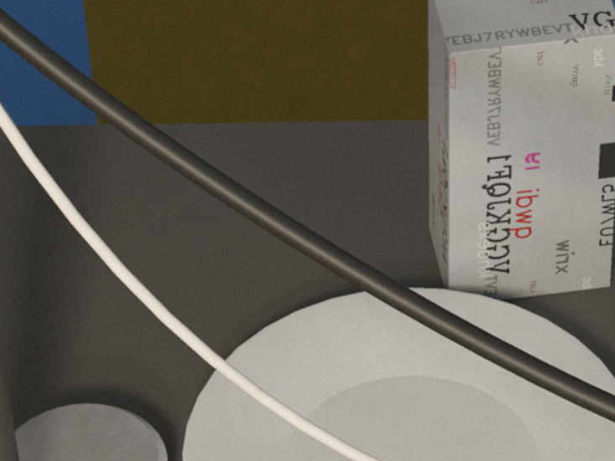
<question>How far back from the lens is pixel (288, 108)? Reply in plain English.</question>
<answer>Estimated at 2.69 meters.</answer>
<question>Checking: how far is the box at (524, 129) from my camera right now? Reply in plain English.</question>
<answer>Roughly 1.4 meters.</answer>
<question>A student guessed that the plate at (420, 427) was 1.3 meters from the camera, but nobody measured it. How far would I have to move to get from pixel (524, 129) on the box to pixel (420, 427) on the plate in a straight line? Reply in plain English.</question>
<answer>I get 0.16 meters.</answer>
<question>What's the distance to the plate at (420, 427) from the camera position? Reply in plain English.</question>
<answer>It's 1.41 meters away.</answer>
